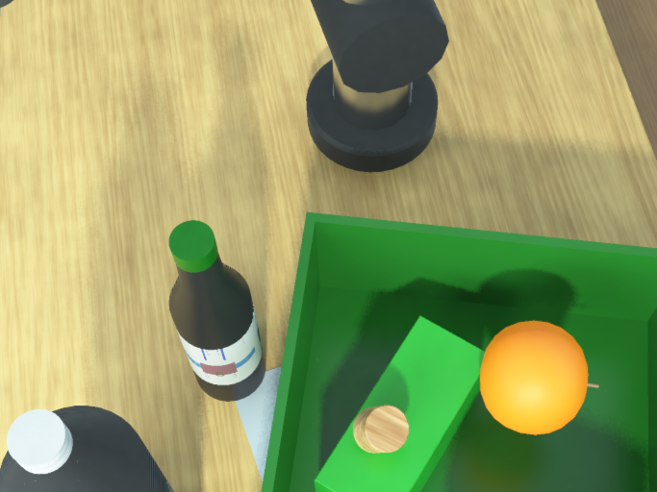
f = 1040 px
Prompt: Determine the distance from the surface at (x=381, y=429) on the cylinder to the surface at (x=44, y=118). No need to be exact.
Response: Estimated: 48 cm.

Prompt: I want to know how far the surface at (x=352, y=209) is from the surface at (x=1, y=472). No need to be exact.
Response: The distance is about 44 cm.

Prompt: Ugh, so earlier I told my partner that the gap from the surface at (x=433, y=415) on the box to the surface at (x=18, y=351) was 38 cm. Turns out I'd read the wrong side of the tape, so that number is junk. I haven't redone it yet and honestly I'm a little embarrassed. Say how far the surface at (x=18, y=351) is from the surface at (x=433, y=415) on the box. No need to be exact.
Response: Straight line: 37 cm.

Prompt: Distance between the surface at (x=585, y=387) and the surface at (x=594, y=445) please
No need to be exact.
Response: Looks like 12 cm.

